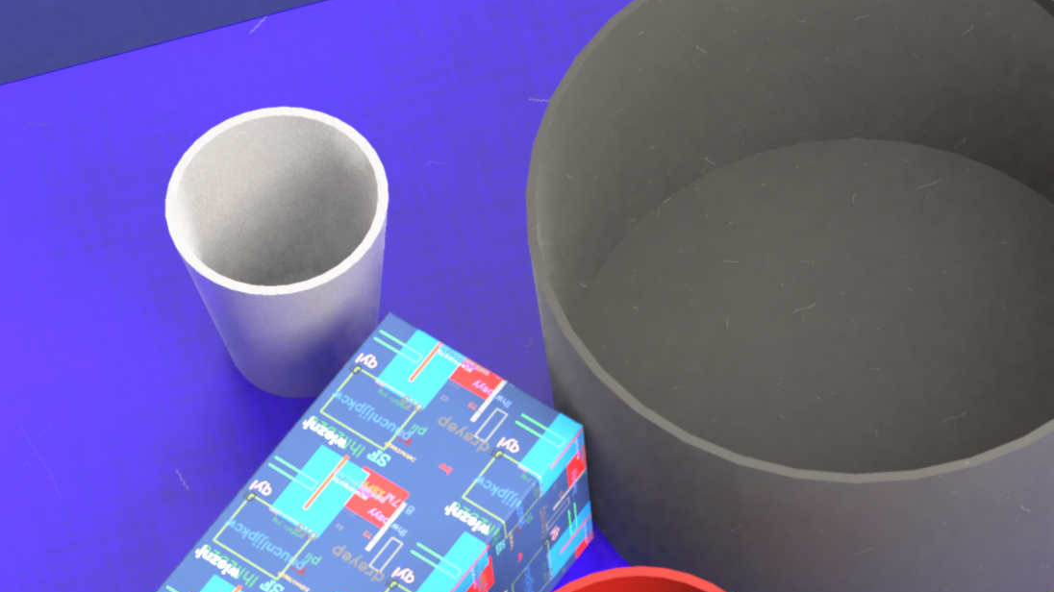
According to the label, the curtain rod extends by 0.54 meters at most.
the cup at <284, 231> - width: 0.07 meters
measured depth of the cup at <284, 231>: 1.48 meters
